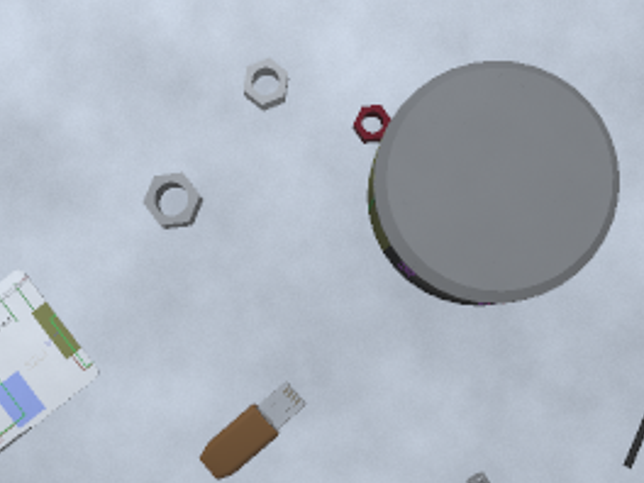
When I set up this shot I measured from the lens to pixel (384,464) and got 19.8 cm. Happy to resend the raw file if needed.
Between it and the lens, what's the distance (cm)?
That's 19.8 cm.

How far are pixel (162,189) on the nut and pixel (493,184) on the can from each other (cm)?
I get 9.1 cm.

